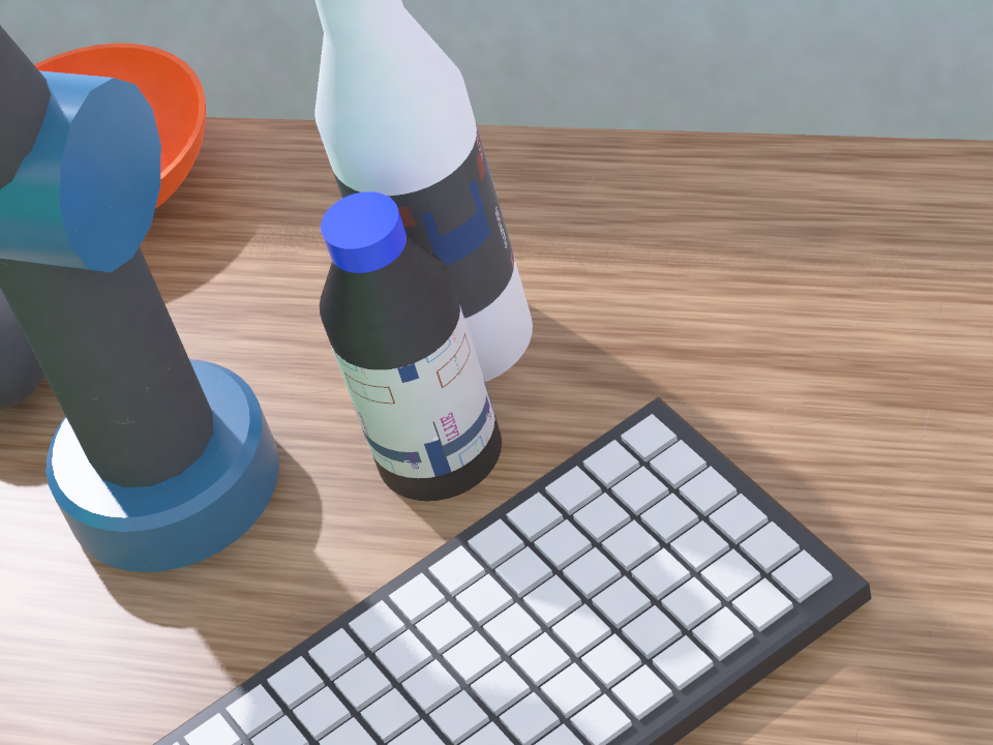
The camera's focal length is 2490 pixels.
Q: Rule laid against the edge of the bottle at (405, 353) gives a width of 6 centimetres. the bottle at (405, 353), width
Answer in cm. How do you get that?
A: Actual size = 6.0 cm (from the question)
No estimate is needed, so the answer is 6.0 cm.
